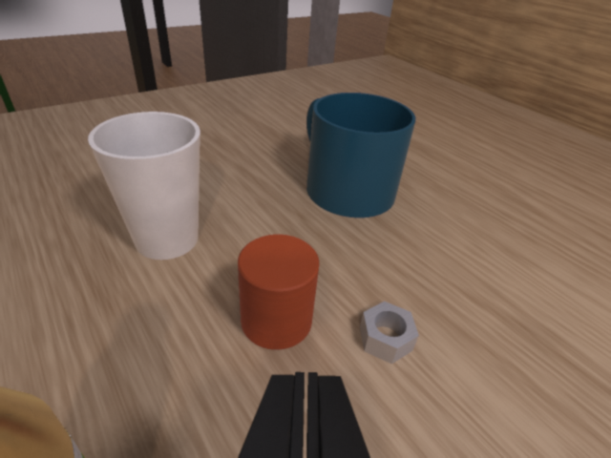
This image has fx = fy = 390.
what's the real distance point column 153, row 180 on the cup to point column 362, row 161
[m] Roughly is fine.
About 0.17 meters
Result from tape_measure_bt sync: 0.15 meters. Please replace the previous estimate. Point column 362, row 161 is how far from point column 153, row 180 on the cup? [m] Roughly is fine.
0.15 meters
